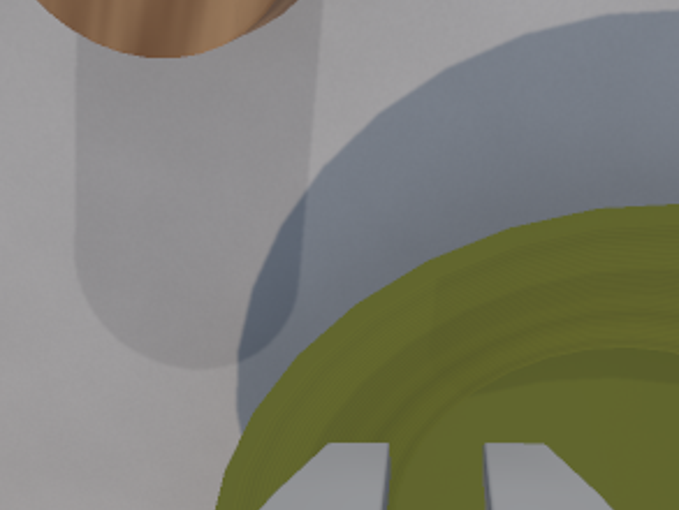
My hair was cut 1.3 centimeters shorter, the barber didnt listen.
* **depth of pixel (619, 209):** 11.1 centimeters
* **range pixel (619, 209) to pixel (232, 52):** 6.9 centimeters
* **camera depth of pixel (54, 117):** 13.8 centimeters
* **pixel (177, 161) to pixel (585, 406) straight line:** 9 centimeters
